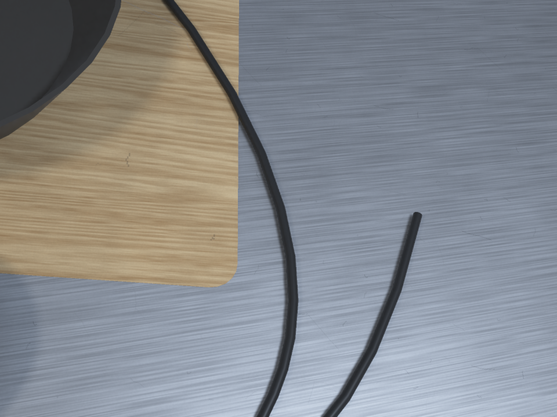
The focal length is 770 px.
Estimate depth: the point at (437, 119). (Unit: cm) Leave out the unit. 47.3
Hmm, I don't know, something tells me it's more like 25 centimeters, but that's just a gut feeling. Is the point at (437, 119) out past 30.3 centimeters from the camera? yes
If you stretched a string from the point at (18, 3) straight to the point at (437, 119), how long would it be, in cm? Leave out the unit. 25.9
